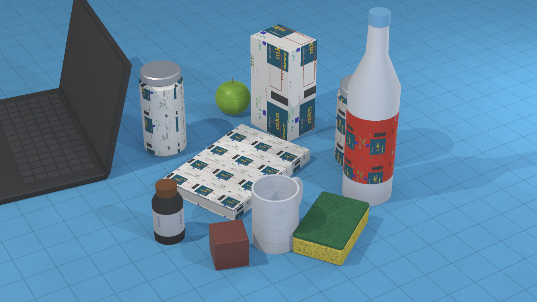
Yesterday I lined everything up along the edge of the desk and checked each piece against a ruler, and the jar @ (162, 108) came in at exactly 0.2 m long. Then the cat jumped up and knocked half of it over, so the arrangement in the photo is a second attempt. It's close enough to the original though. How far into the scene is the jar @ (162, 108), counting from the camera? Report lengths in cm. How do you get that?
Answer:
Real size ≈ 20.0 cm (given)
Edge pixels: (159, 60), (167, 156)
Size in the image = √((167 - 159)² + (156 - 60)²) = 96 px
Focal length ≈ 890 px
Distance = focal length · real size / size in the image = 890 · 20.0 / 96 = 185.4 cm
